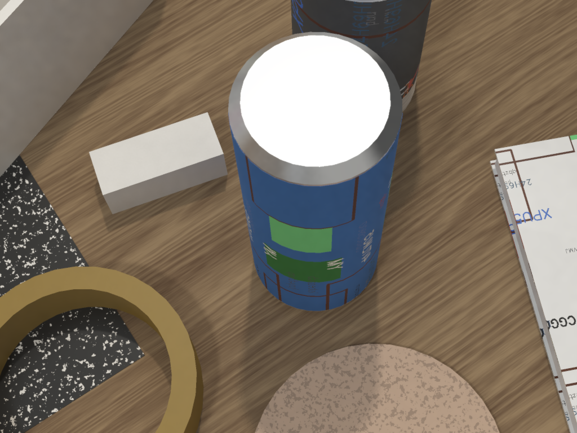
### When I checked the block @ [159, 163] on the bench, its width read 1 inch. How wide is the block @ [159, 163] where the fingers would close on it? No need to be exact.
1 inch.

